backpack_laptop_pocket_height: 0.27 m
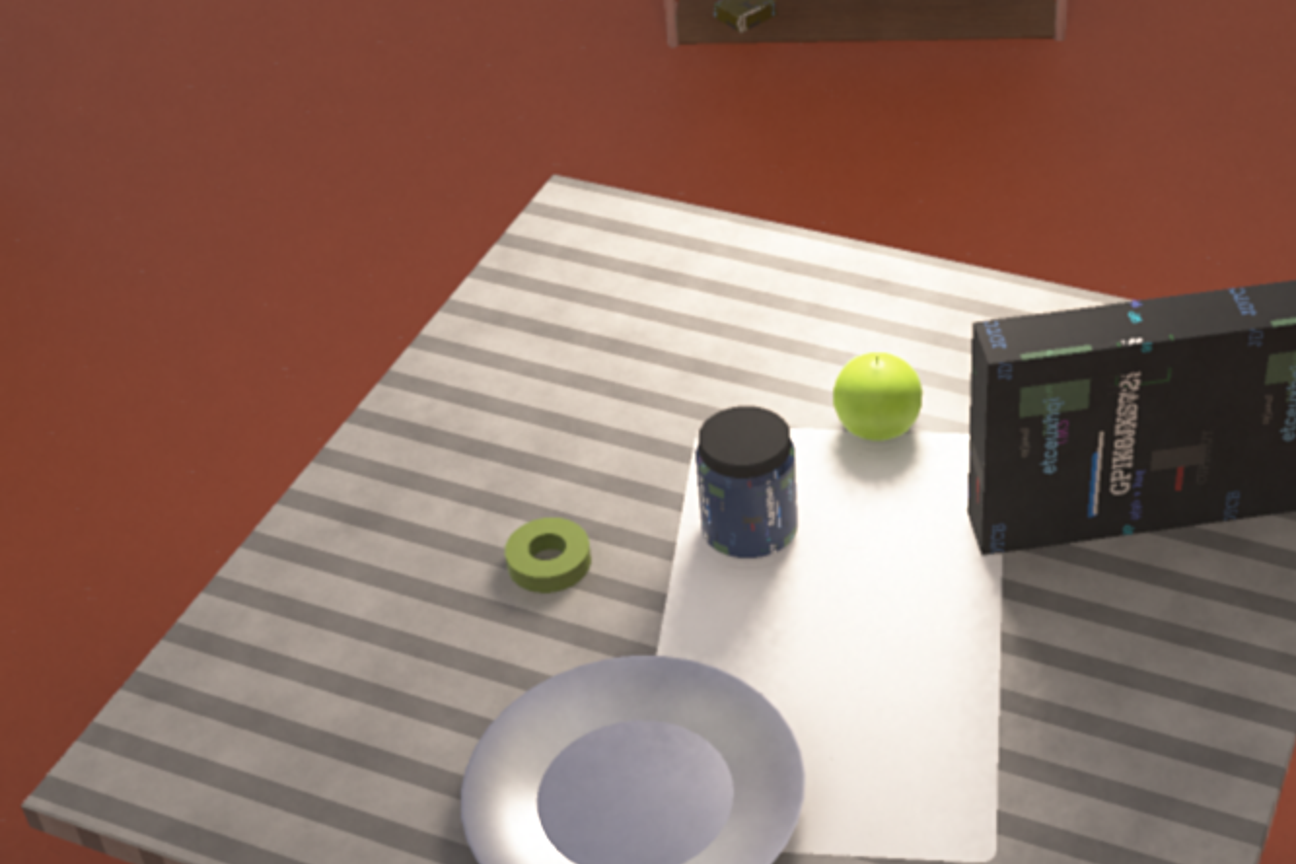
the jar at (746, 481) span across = 0.08 m
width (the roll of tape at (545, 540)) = 0.07 m
